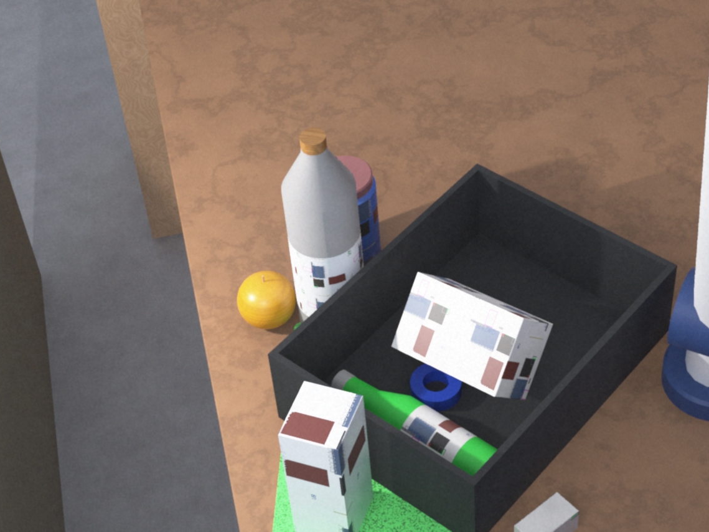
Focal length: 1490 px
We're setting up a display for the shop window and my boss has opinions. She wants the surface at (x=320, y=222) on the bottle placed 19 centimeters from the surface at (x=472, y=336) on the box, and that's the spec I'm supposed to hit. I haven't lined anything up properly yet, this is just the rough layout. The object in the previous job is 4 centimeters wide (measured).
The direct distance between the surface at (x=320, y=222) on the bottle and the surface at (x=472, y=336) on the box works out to 22 centimeters.
